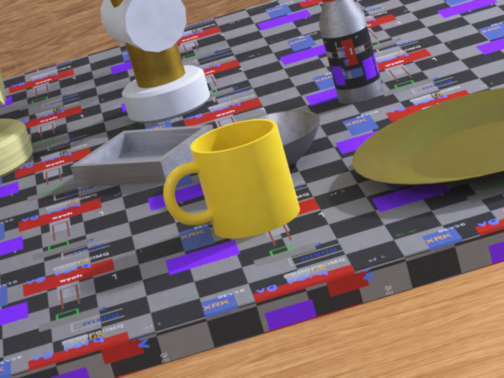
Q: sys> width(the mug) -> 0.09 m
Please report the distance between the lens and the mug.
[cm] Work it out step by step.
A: Physical size = 9.0 cm (your figure)
Edges: (164, 201), (288, 167)
Apparent size = √((288 − 164)² + (201 − 167)²) = 129 px
Focal length ≈ 2040 px
Distance from the camera = focal length × physical size ÷ apparent size = 2040 × 9.0 ÷ 129 = 142.3 cm
